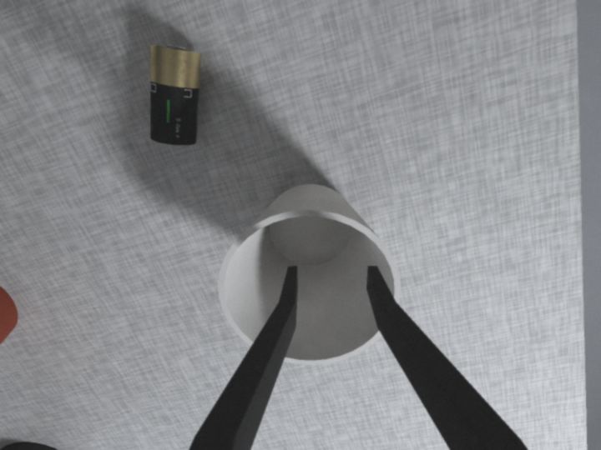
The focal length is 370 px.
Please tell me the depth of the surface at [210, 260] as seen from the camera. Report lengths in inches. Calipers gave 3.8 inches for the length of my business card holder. Around 10.4 inches.
